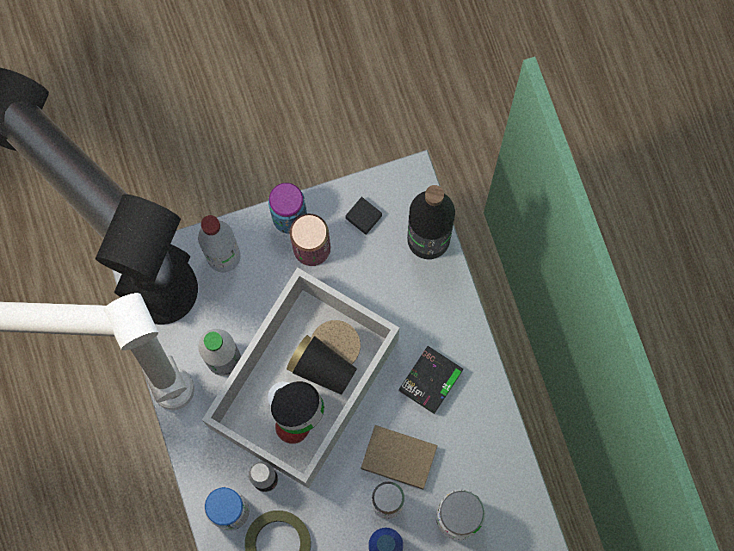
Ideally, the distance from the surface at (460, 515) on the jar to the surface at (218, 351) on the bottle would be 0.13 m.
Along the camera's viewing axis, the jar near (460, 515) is 2.59 m out.
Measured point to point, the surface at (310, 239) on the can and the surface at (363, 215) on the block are 0.15 m apart.
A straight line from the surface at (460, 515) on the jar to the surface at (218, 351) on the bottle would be 0.48 m long.
